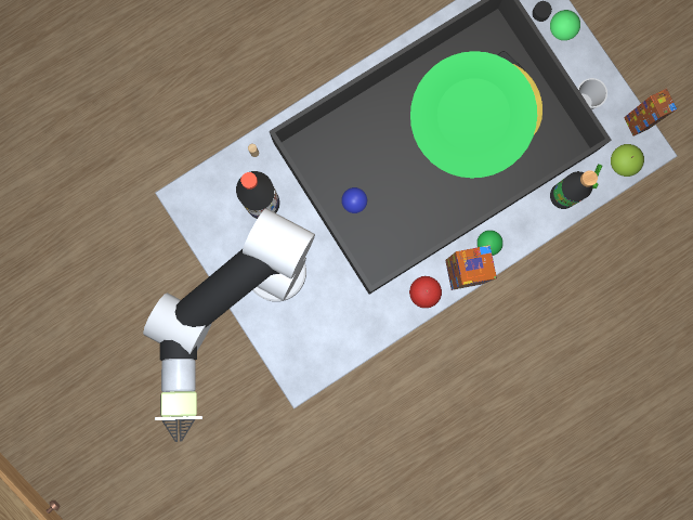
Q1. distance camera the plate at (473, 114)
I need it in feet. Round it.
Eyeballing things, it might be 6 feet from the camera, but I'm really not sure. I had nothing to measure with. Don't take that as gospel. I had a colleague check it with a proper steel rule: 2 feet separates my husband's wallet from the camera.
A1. 7 feet.

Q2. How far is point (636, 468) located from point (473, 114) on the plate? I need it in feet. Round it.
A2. 4 feet.

